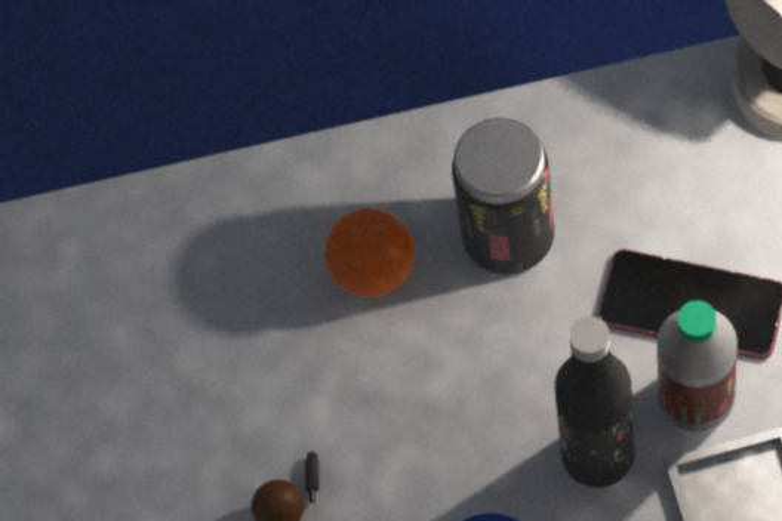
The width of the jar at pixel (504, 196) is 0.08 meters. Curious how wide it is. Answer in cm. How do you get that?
Actual size ≈ 8.0 cm (from the question)
No estimate is needed, so the answer is 8.0 cm.
